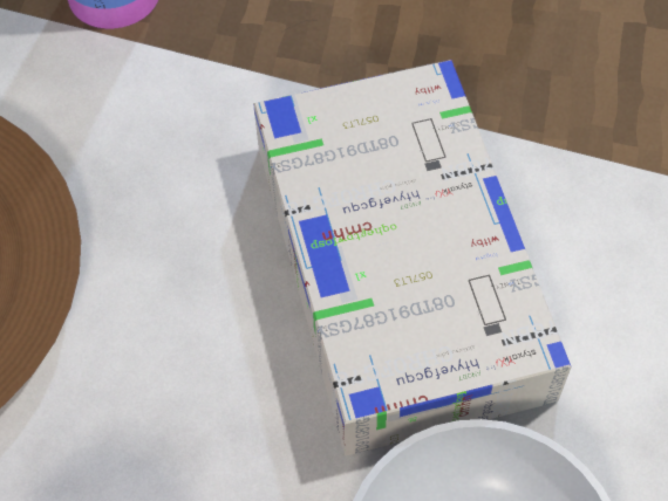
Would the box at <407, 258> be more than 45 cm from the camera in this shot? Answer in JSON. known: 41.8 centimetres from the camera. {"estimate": false}
